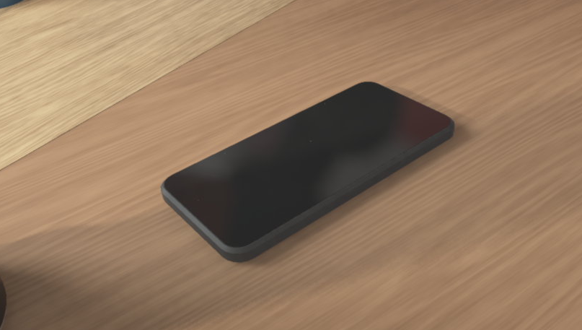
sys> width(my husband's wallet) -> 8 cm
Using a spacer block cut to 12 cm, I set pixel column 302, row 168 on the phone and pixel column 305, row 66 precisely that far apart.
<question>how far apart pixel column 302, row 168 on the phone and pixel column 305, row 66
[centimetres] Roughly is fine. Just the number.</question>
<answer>12</answer>
